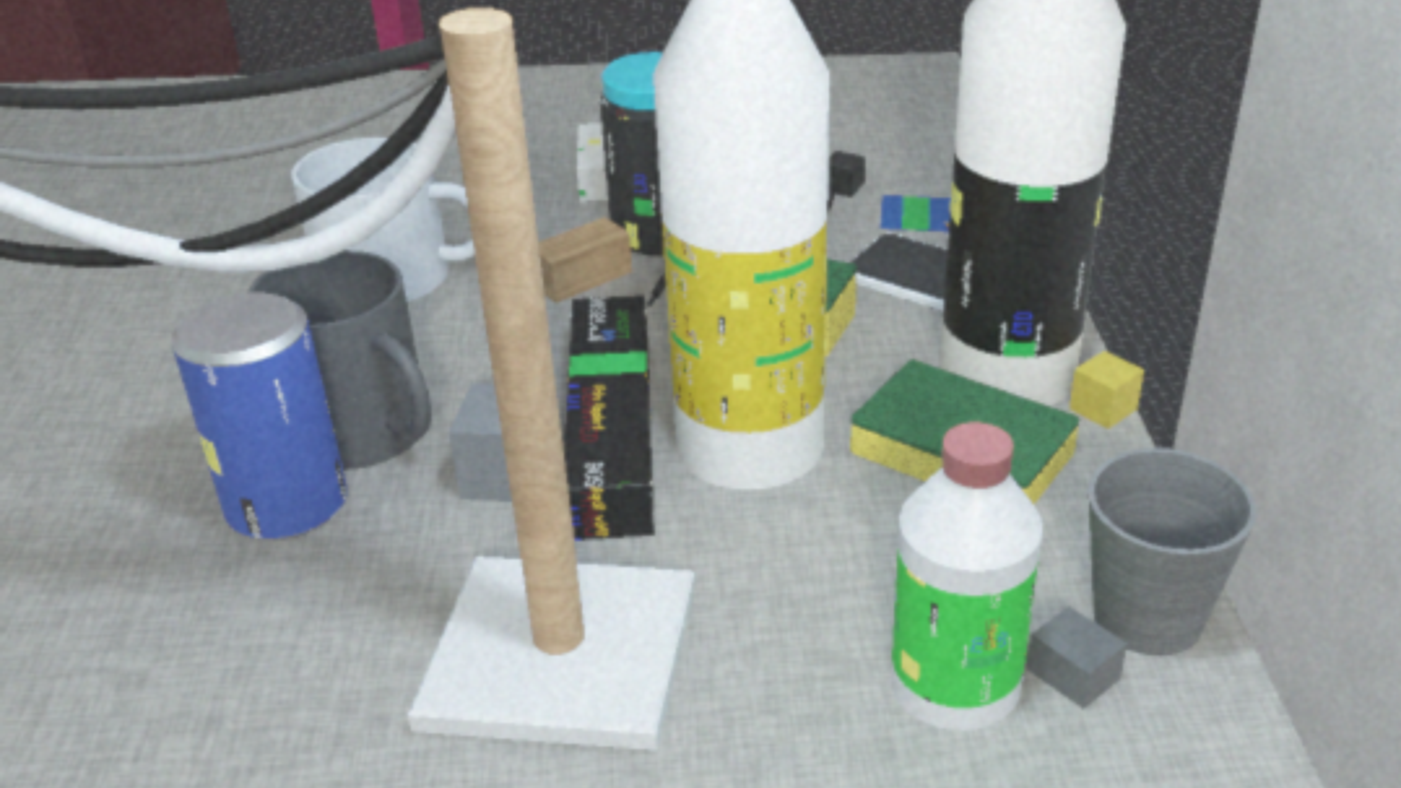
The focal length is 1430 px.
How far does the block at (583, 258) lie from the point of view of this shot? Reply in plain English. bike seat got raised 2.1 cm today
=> The z-distance from the camera to the block at (583, 258) is 98.1 cm.
